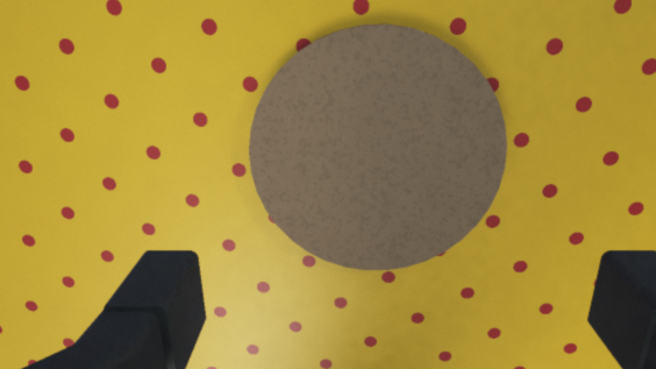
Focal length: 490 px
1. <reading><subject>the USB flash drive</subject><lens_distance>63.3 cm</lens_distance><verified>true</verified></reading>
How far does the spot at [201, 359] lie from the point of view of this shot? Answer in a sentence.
It's 23.3 cm away.
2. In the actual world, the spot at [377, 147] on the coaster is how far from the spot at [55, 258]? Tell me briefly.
Roughly 15 cm.
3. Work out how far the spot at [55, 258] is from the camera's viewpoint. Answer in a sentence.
Its depth is about 21.8 cm.
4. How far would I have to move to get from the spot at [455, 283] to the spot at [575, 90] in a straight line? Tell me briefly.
About 8.9 cm, straight-line.
